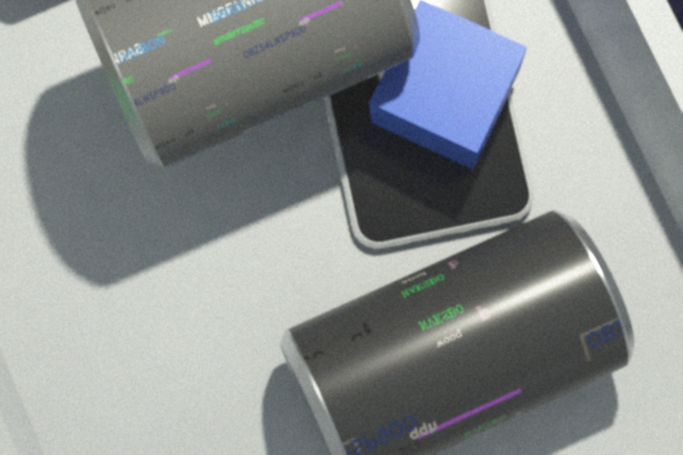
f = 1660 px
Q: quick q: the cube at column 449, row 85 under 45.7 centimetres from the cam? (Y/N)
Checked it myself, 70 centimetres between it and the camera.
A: N.
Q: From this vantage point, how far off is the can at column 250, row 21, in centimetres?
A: Depth: 64.2 centimetres.
